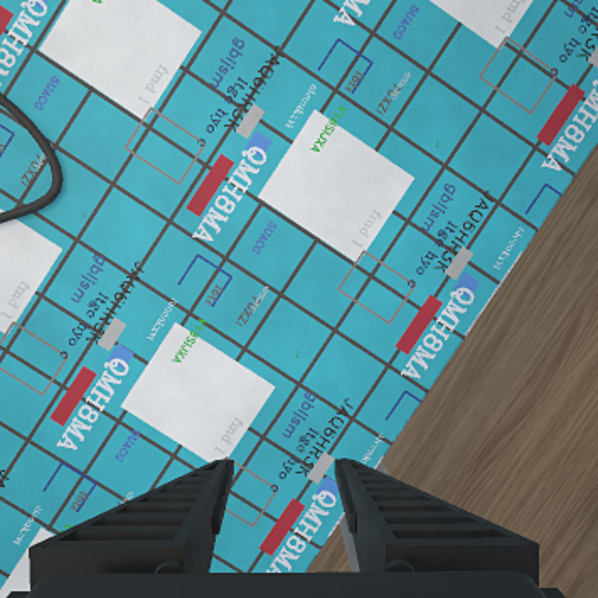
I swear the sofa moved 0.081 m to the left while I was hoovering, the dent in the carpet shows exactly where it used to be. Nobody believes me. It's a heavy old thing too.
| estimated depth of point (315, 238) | 0.302 m |
